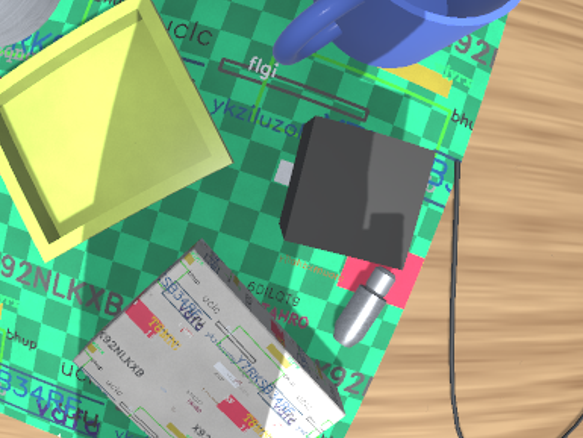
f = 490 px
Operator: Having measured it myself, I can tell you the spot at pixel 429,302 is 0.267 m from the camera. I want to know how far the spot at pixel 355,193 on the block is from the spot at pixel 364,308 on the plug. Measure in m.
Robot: 0.073 m
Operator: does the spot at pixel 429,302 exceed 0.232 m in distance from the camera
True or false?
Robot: true
